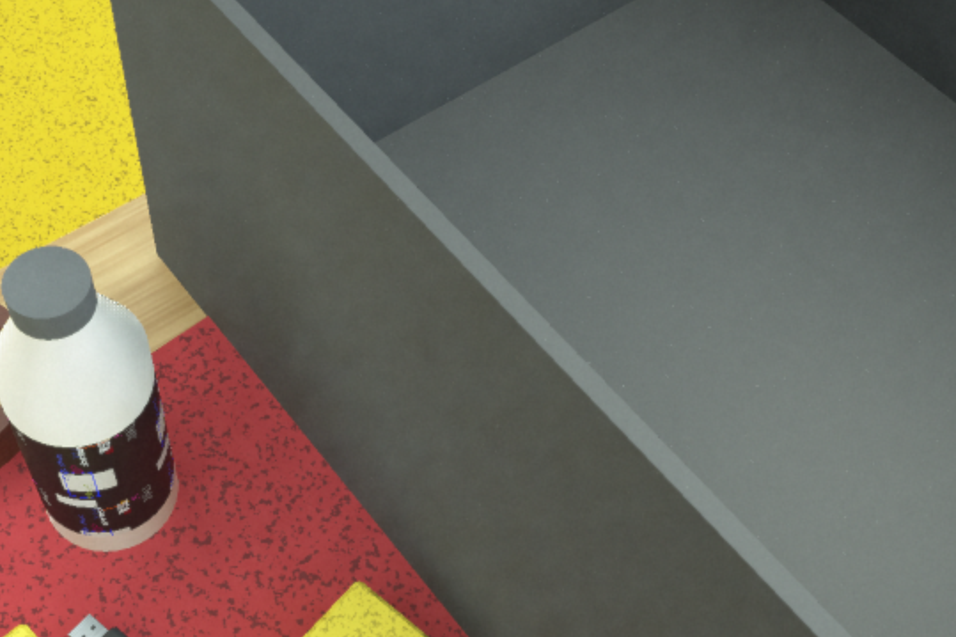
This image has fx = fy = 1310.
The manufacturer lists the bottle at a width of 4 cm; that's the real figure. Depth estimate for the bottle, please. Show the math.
Physical size = 4.0 cm (from the question)
Endpoints: (12, 425), (153, 369)
Apparent size = sqrt((153 - 12)**2 + (425 - 369)**2) = 152 px
Distance = focal length * physical size / apparent size = 1310 * 4.0 / 152 = 34.5 cm
